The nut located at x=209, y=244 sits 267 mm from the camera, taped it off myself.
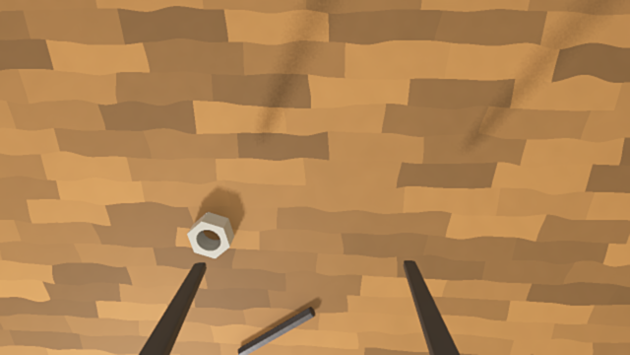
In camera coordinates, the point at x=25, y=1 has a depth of 217 mm.
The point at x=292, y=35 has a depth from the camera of 216 mm.
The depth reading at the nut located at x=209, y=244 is 267 mm.
